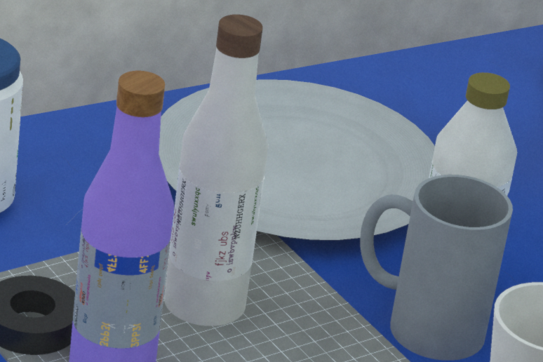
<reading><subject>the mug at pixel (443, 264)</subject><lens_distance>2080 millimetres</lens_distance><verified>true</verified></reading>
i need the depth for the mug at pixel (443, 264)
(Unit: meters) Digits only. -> 2.08
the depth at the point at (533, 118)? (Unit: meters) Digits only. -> 2.53
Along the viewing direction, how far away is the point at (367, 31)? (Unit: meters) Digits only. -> 2.97
